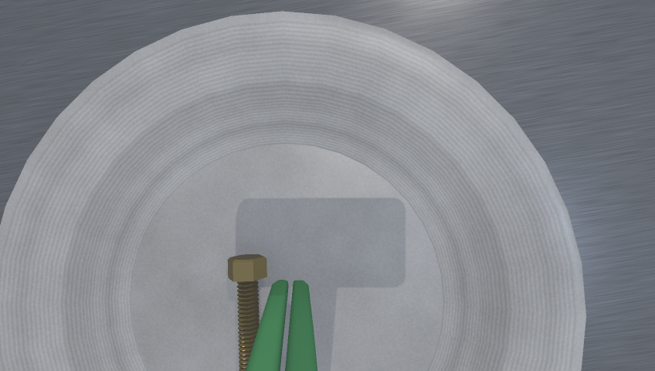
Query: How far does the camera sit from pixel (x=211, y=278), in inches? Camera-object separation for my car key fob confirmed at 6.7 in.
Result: 5.8
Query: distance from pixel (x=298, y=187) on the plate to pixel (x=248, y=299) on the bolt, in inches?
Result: 1.8
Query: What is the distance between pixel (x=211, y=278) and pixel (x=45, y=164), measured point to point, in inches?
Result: 2.8
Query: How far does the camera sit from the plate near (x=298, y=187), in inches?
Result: 5.8
